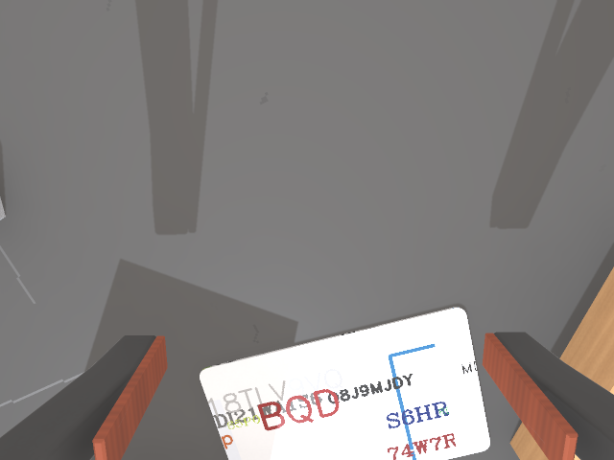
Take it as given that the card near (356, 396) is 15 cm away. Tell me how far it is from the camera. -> 15 cm
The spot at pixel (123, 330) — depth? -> Around 14.4 cm
